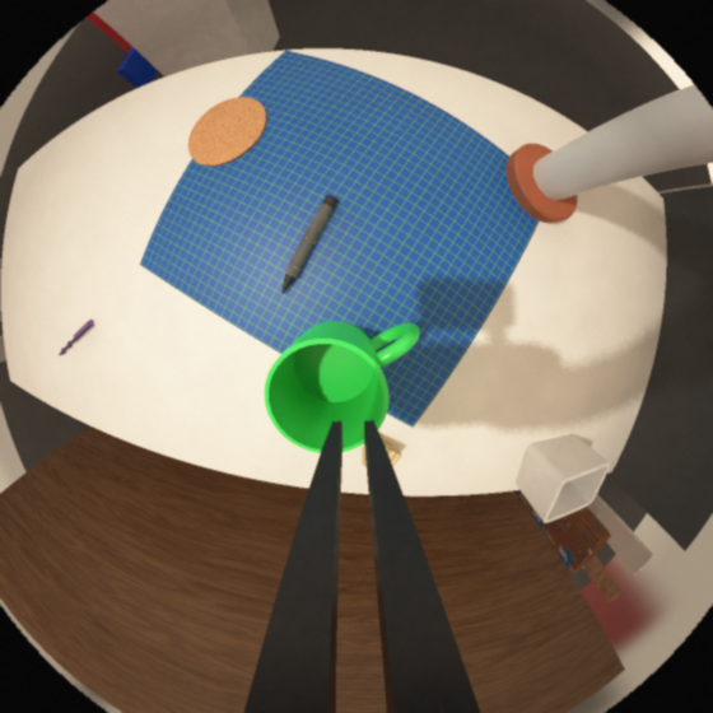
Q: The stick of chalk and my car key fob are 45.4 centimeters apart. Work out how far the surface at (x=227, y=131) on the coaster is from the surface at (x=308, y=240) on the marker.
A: Somewhere around 16 centimeters.
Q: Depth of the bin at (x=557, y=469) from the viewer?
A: It's about 22.1 centimeters away.
